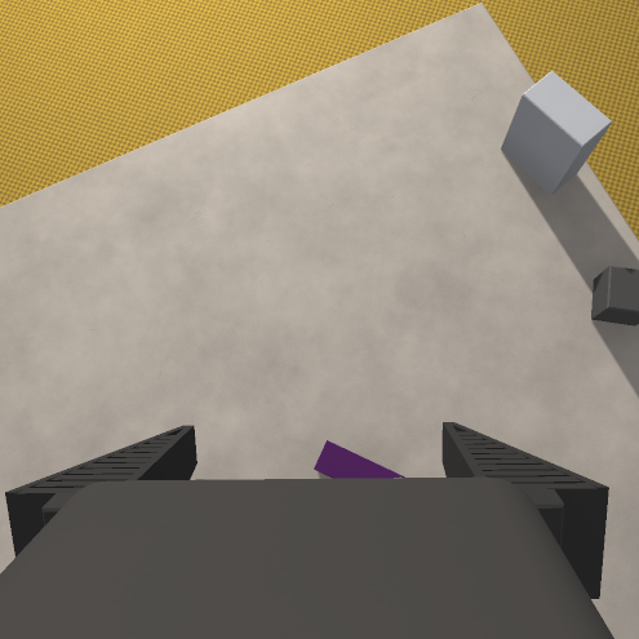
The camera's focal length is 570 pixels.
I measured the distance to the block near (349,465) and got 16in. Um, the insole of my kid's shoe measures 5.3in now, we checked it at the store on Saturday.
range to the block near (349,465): 16in
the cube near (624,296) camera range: 16.4in
